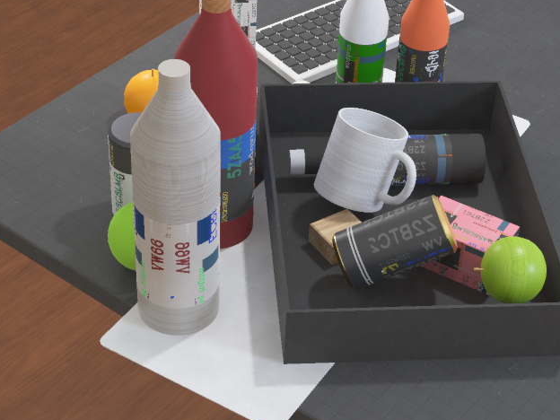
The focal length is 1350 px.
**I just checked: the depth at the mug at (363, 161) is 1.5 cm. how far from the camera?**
About 1.5m, going by the photo. Is 1.5 cm a typo?

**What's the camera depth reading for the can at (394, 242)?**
around 1.42m

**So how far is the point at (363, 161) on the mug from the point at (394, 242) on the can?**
around 0.12m

